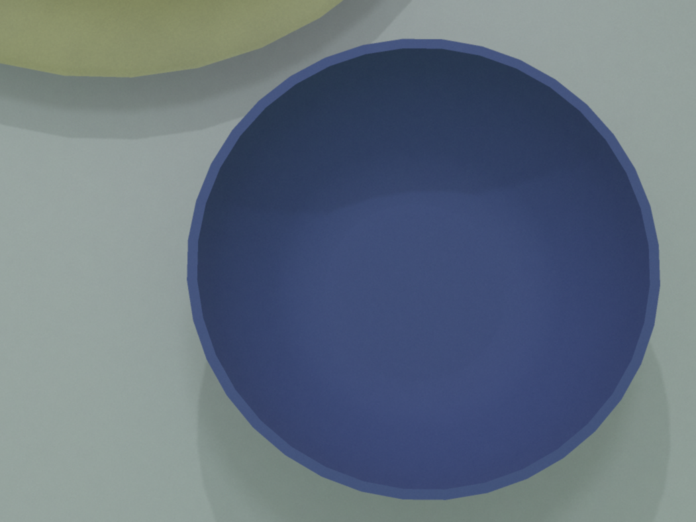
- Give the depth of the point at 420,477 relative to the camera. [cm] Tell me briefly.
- Somewhere near 53.7 cm.
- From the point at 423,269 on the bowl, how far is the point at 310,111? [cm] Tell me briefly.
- It comes to 6.2 cm.
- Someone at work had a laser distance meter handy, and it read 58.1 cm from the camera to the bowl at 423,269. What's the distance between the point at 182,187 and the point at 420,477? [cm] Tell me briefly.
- 12.5 cm
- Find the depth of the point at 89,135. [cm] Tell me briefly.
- 59.2 cm.
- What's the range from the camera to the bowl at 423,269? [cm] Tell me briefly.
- It's 58.1 cm away.
